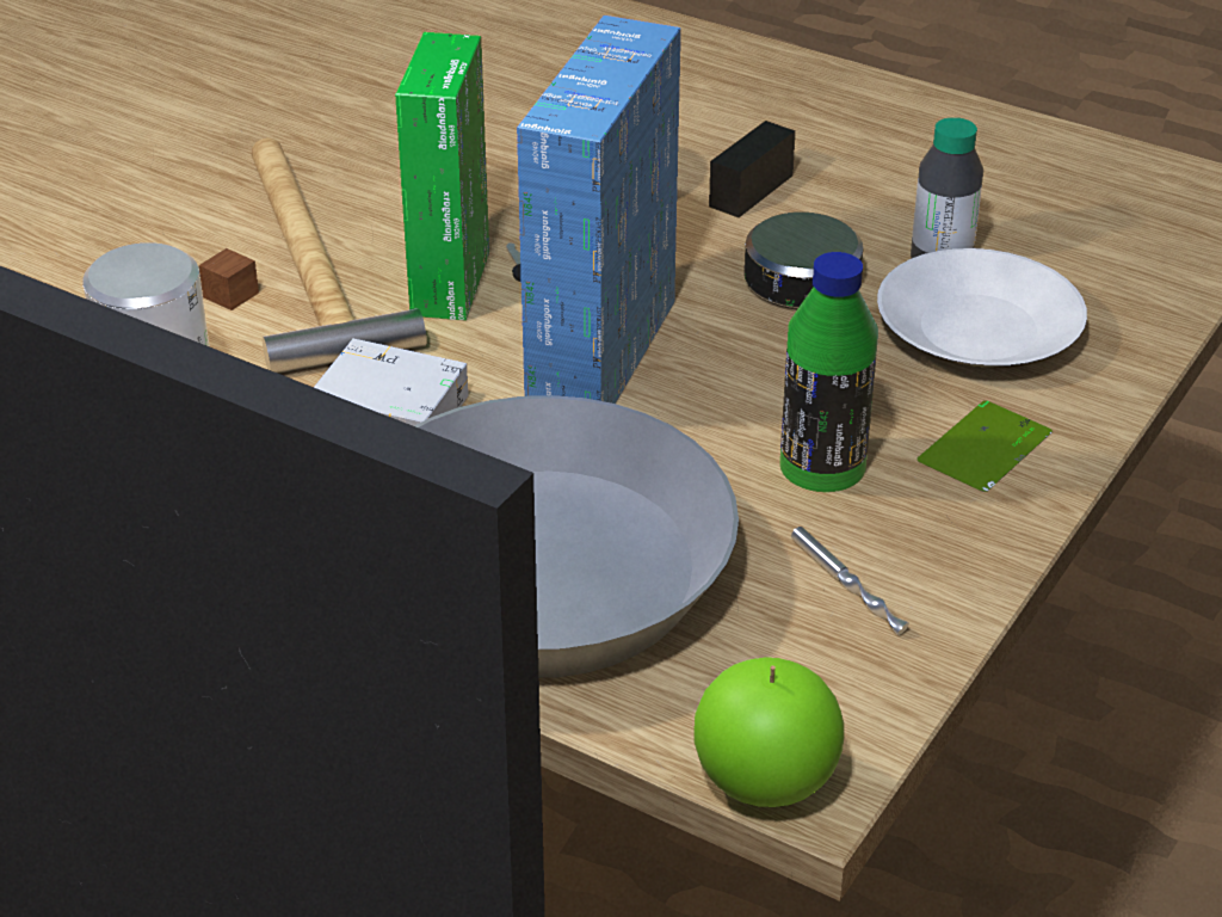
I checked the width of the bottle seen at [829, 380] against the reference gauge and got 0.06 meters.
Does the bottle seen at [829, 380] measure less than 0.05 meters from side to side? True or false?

false

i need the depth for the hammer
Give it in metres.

1.7 meters

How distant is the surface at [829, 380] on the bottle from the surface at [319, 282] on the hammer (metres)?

0.44 meters

